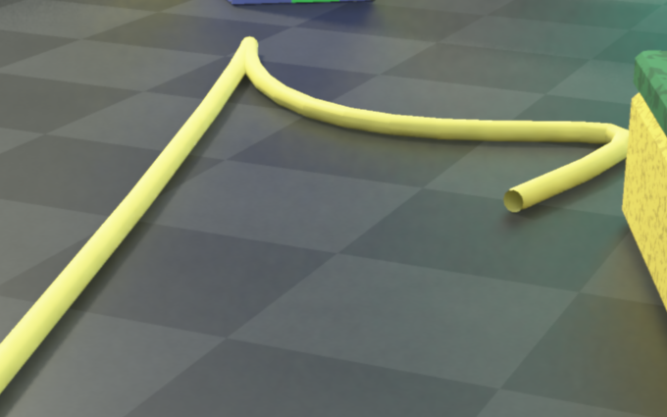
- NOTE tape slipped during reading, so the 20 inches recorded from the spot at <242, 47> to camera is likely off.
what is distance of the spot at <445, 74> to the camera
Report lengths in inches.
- Approx. 15.2 inches
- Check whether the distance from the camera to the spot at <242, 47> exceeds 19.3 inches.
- No
